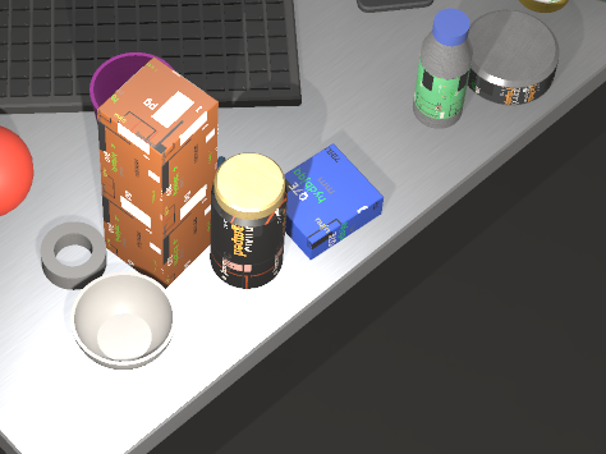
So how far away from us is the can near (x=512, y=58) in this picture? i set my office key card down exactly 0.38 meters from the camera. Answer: 1.83 meters
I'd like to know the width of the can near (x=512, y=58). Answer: 0.07 meters
